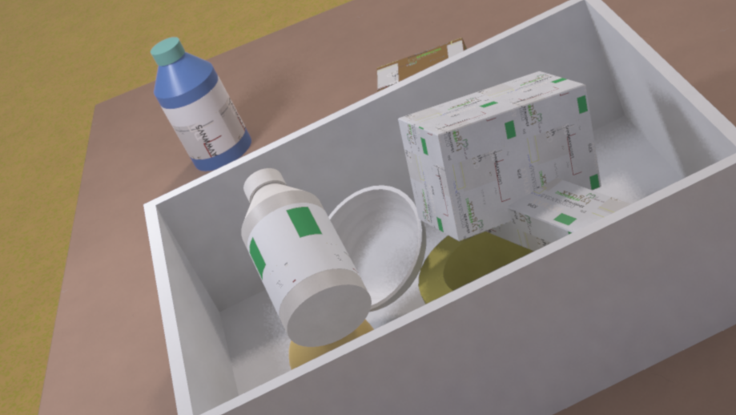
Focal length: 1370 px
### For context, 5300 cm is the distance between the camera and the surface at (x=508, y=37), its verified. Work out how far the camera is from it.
About 109.4 cm, going by the photo. Is 5300 cm a typo?

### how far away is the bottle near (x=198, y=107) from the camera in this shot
133 cm

